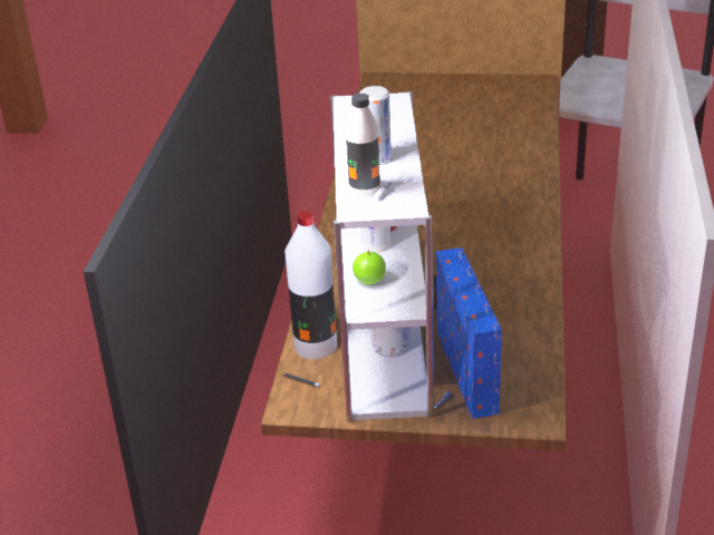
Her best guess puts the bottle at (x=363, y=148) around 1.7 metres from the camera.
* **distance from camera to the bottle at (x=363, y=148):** 1.98 metres
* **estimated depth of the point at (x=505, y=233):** 2.73 metres
